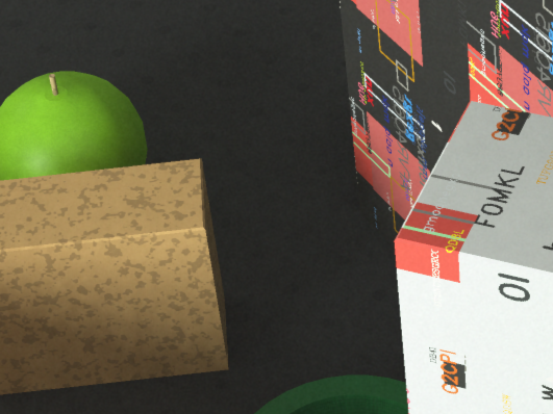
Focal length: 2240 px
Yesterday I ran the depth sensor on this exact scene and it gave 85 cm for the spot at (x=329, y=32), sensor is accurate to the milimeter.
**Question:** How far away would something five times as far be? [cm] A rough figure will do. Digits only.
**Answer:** 425

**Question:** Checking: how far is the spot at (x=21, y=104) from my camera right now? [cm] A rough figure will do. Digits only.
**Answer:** 76

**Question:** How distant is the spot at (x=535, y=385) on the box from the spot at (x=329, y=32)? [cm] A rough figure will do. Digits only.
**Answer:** 33

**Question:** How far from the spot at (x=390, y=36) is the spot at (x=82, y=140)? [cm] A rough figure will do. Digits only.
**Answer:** 12

